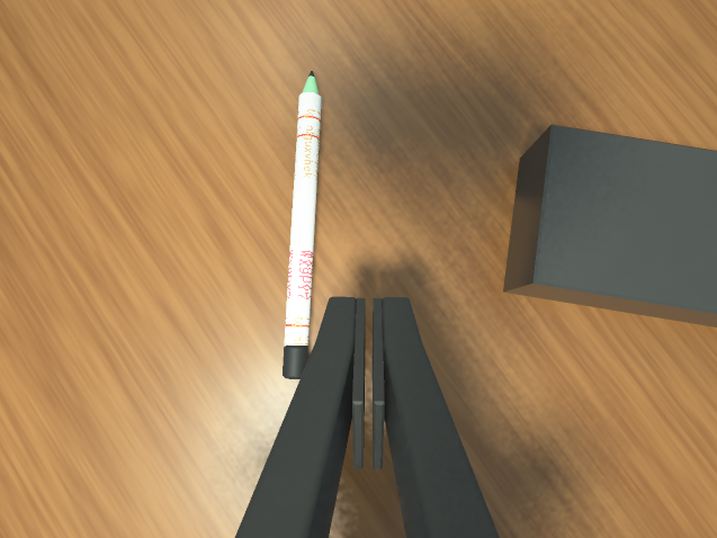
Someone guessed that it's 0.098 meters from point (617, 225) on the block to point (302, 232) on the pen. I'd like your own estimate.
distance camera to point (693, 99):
0.197 meters
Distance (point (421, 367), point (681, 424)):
0.135 meters
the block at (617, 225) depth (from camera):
0.156 meters
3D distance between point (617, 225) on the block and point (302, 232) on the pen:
0.108 meters
